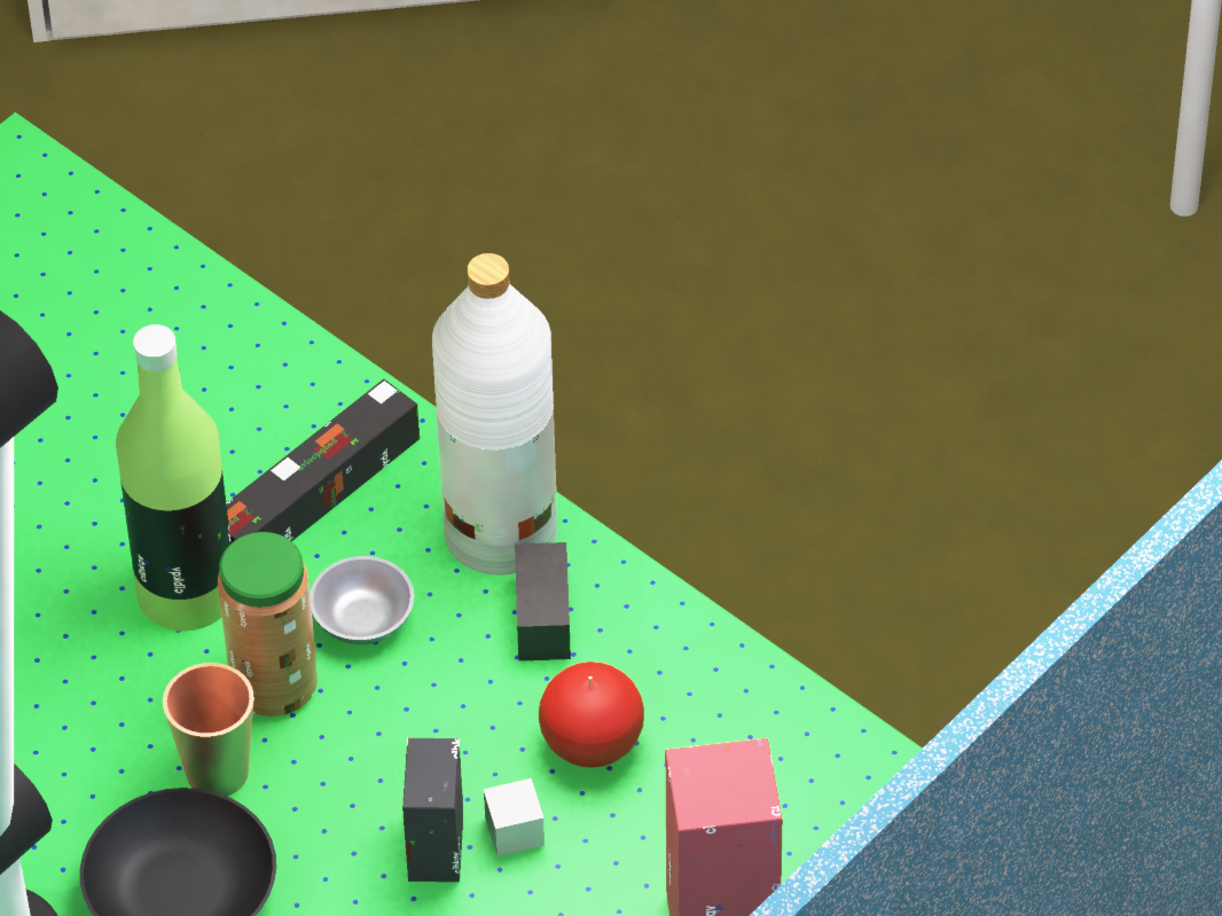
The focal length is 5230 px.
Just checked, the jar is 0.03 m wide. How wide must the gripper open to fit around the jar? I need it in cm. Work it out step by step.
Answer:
True size = 3.0 cm, as given
There's nothing to calculate: the width is 3.0 cm.
